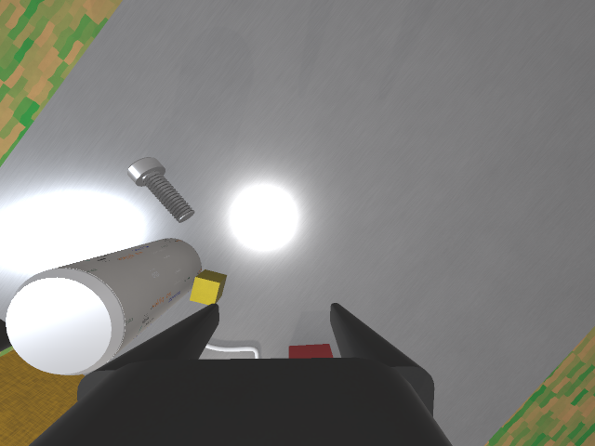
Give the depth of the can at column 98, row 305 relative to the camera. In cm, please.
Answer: 12.4 cm
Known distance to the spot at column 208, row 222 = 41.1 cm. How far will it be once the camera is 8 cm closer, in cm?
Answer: 33.1 cm
